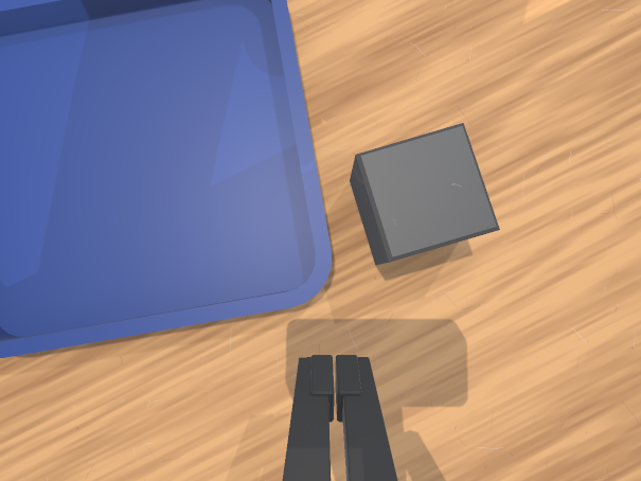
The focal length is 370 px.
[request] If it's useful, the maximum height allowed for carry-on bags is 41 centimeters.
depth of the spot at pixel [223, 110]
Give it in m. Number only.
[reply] 0.177
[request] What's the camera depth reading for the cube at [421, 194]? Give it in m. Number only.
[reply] 0.132
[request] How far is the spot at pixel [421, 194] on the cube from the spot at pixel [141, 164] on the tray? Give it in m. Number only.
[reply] 0.13
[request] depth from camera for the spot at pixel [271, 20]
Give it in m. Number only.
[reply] 0.18
